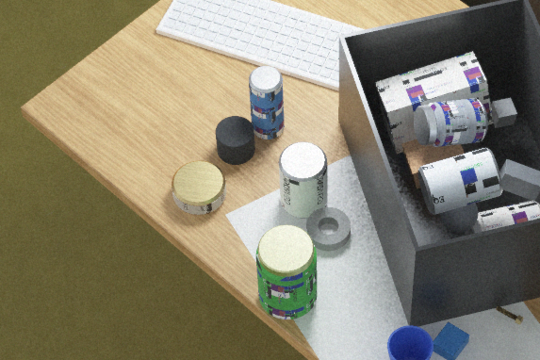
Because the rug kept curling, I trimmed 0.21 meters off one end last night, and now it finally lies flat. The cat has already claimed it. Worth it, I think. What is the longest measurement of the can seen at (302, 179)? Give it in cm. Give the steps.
Distance ≈ 260.5 cm
Edges: (302, 141), (302, 217)
Span in pixels = 217 - 141 = 76 px
Focal length ≈ 1690 px
Real span = distance · span in pixels / focal length = 260.5 · 76 / 1690 = 11.7 cm
